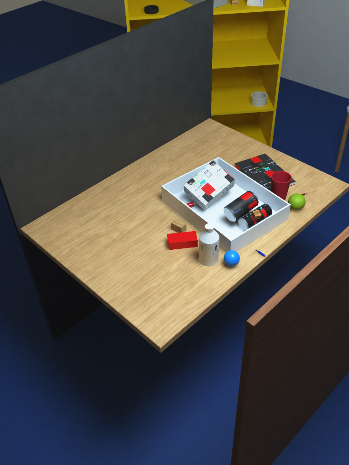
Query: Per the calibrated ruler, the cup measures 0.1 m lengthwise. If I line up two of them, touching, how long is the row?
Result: 0.2 m
